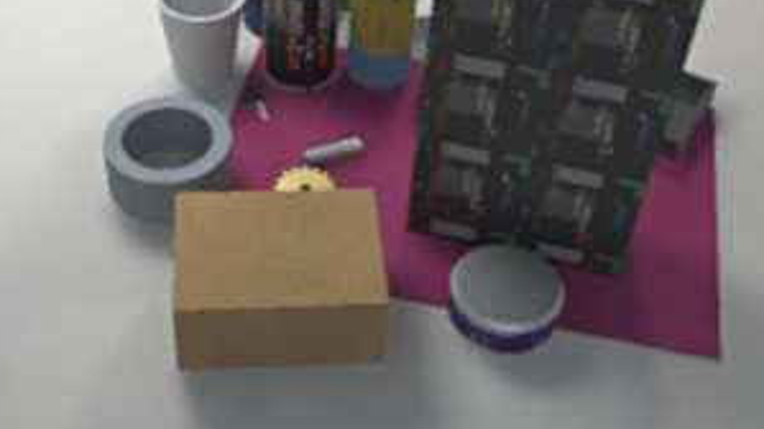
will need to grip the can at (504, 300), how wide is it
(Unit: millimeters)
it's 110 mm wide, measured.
110 mm
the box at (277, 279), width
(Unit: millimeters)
Roughly 204 mm
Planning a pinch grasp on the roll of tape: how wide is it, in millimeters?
Roughly 138 mm
